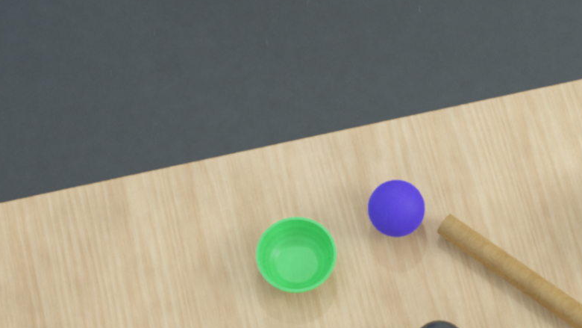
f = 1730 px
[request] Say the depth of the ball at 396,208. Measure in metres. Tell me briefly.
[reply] Maybe 1.8 metres.
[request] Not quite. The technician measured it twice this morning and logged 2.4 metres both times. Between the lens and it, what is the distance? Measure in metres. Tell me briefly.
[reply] The answer is 2.4 metres.
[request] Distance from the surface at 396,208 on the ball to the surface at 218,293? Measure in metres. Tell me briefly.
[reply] It comes to 0.3 metres.
